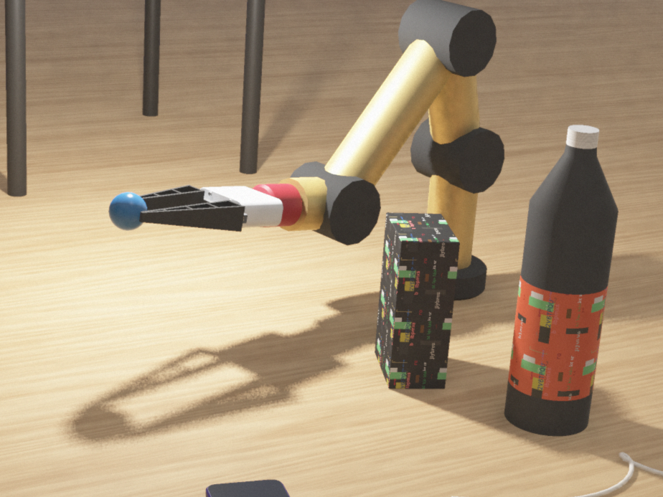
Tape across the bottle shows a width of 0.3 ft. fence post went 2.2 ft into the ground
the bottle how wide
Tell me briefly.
0.3 ft

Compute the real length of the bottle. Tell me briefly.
It's 1.1 ft long.

